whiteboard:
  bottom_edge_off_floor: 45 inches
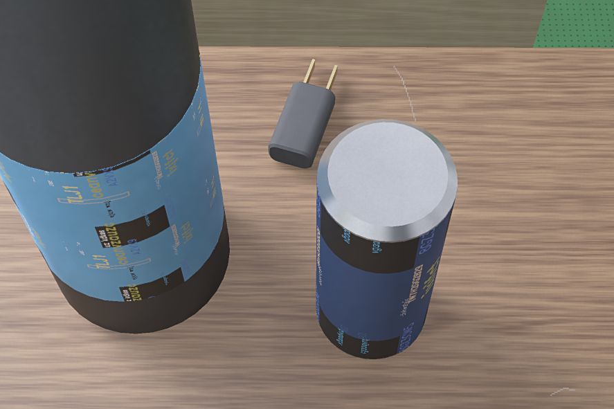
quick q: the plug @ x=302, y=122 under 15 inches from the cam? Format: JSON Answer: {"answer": false}
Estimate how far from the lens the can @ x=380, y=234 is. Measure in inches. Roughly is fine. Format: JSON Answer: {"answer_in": 15}
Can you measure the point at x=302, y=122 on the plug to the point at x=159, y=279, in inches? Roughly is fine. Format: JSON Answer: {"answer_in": 5}
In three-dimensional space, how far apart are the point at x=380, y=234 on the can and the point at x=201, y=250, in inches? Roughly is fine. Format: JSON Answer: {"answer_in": 4}
